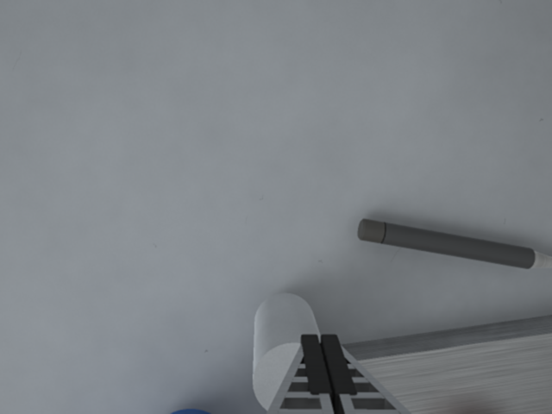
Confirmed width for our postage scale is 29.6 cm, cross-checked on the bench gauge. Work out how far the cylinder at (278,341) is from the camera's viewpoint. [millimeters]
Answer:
190 mm
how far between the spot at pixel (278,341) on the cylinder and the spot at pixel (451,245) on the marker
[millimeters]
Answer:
116 mm
